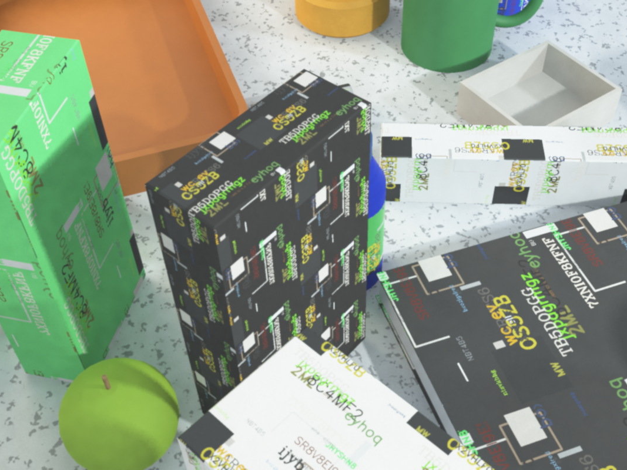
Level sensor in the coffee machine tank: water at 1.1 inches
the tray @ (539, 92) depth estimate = 25.9 inches.
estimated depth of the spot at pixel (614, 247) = 20.5 inches.
